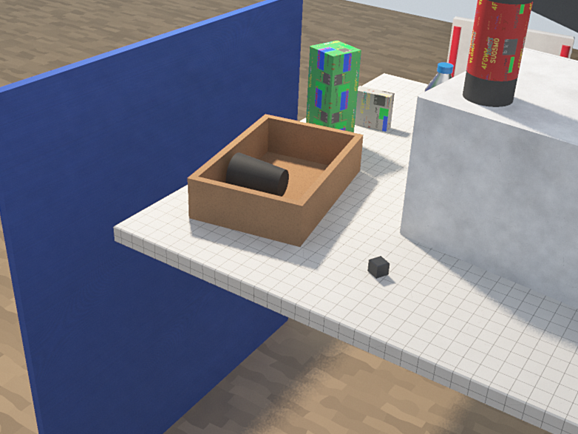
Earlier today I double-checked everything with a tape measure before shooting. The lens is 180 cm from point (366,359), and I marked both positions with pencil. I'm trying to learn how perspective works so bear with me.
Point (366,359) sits 180 cm from the camera.
